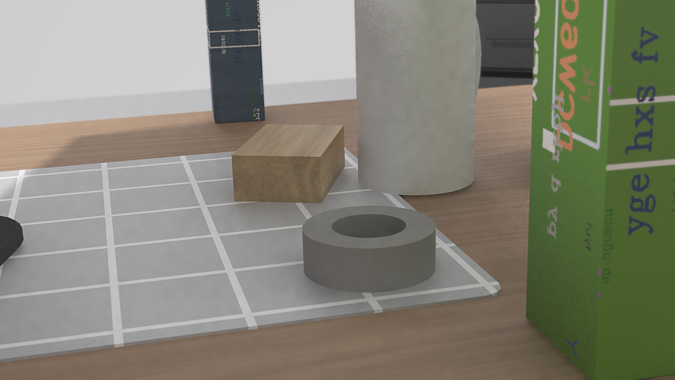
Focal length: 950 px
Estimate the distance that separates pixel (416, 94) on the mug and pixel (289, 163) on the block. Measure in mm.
76 mm
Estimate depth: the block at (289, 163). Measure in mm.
499 mm
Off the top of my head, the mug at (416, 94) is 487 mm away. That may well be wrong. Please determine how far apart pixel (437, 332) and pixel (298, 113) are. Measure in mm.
407 mm
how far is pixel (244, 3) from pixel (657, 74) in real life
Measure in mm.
447 mm
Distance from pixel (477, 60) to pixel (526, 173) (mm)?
76 mm
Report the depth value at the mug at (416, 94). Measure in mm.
496 mm
